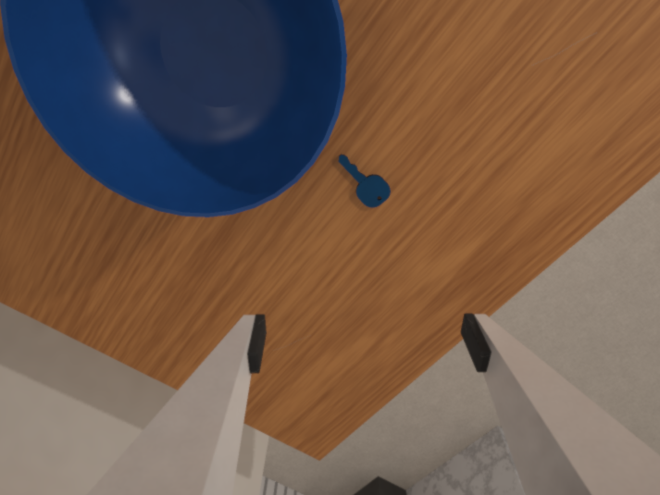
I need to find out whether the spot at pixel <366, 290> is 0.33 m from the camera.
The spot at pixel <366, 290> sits 0.427 m from the camera.
